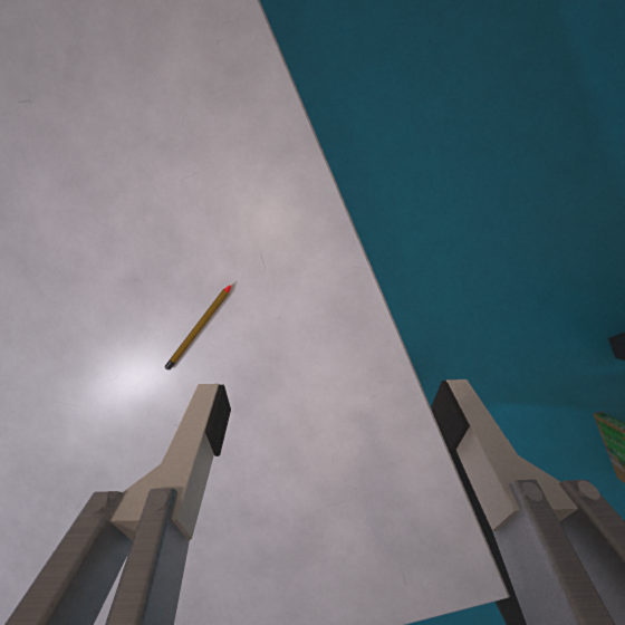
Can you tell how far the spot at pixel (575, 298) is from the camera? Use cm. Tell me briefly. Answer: Estimated at 107 centimetres.
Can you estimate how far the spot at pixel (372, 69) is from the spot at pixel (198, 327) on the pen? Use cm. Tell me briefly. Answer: roughly 125 centimetres
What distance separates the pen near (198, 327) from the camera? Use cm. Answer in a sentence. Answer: It's roughly 29 centimetres from the lens.
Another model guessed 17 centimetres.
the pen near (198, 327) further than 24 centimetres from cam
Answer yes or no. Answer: yes
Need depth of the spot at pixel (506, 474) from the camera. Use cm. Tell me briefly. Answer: Looks like 8 centimetres.
